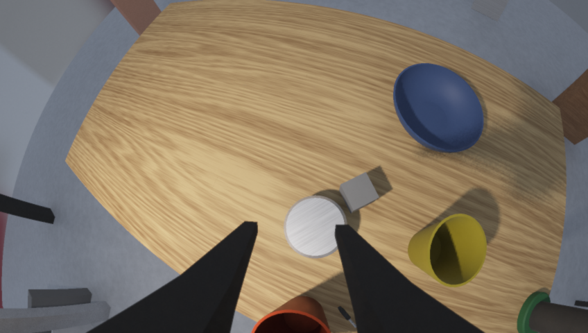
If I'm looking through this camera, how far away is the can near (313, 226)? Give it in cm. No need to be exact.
Approximately 30 centimetres

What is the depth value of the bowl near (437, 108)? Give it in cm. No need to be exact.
Approximately 35 centimetres

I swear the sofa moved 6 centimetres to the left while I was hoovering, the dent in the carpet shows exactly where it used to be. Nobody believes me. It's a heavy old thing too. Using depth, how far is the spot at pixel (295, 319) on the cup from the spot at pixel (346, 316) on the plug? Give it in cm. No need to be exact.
Approximately 7 centimetres

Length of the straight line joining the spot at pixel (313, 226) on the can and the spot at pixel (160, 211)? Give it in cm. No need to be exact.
Approximately 28 centimetres

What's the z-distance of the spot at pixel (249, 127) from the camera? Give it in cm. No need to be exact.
Approximately 40 centimetres

